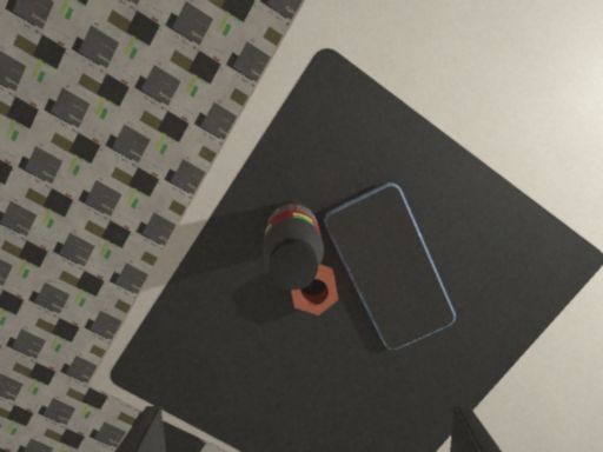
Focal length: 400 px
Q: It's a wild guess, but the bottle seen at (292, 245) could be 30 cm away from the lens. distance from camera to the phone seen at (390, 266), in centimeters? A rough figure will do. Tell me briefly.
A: 35 cm.
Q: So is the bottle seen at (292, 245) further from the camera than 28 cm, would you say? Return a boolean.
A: False
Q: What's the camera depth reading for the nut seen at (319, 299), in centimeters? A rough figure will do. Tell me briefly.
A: 35 cm from the camera.
